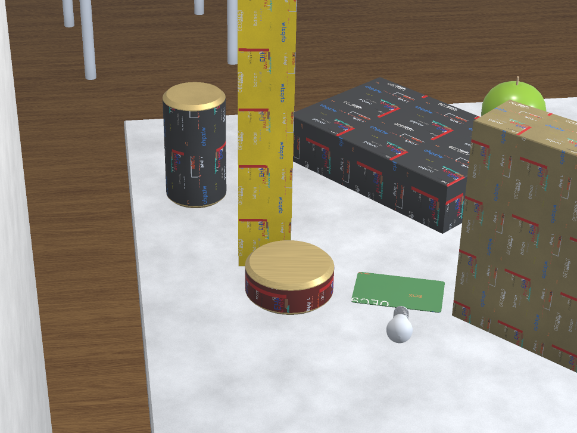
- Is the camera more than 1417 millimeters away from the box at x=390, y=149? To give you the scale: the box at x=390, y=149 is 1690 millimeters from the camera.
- Yes.
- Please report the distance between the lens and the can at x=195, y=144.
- The camera is 1634 millimeters from the can at x=195, y=144.
